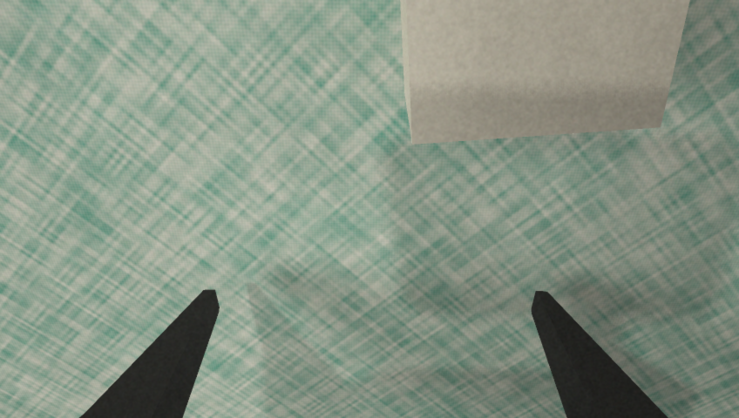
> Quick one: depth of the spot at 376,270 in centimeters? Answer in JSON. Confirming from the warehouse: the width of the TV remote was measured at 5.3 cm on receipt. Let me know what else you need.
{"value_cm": 11.5}
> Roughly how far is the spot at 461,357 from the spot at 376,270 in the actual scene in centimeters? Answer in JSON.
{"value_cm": 3.8}
